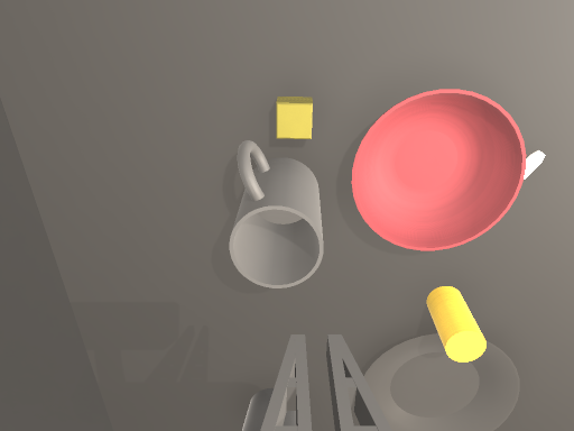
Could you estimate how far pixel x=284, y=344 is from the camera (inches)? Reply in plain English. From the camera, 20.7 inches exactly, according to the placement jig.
20.7 inches, as you mentioned.
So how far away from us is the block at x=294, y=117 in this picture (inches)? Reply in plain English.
It's 15.1 inches away.
